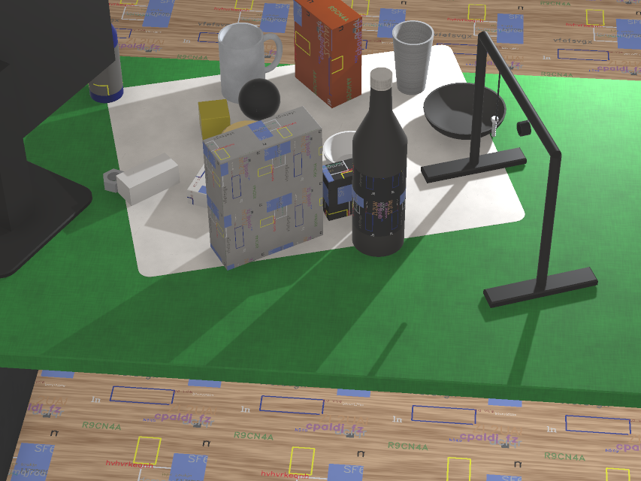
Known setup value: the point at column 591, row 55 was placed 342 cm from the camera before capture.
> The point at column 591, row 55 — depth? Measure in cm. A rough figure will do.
The depth is 342 cm.
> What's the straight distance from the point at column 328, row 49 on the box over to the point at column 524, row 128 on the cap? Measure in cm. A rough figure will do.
It comes to 38 cm.
